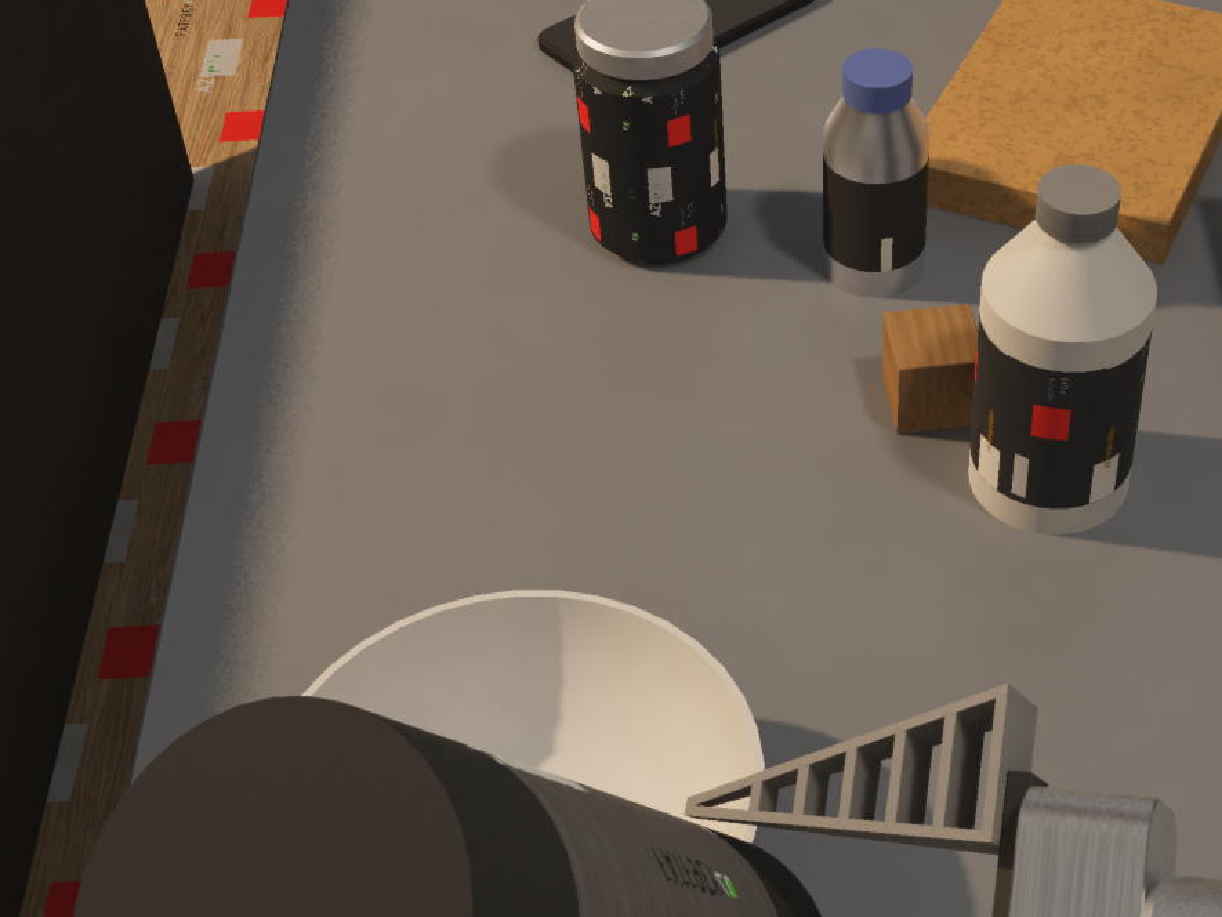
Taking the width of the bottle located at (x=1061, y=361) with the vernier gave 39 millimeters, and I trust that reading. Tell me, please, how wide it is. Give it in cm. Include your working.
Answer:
Real size = 3.9 cm (from the question)
No estimate is needed, so the answer is 3.9 cm.
